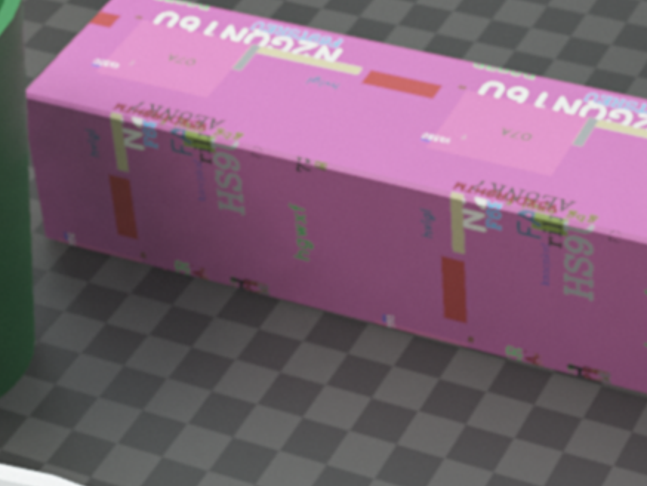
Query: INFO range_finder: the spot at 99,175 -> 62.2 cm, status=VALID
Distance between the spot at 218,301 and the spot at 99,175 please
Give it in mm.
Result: About 45 mm.
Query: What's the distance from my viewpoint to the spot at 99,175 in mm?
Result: 622 mm.
